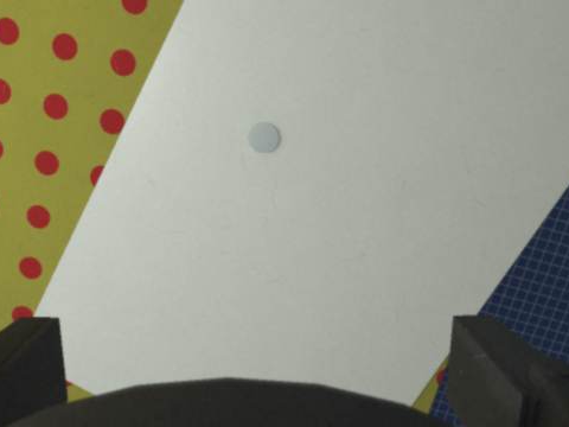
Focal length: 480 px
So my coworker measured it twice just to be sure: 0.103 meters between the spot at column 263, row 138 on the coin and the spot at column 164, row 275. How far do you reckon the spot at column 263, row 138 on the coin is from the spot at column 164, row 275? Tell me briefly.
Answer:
Based on your figure, 0.103 meters.
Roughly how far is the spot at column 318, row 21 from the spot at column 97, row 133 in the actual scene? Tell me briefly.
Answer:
0.139 meters
